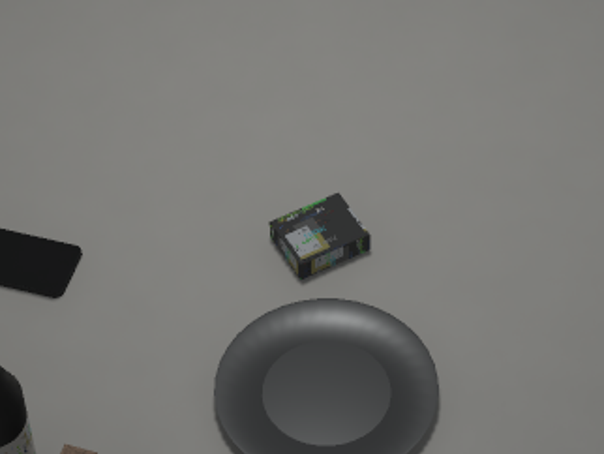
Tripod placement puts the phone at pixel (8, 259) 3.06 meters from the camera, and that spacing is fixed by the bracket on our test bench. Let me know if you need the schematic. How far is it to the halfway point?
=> 1.53 meters
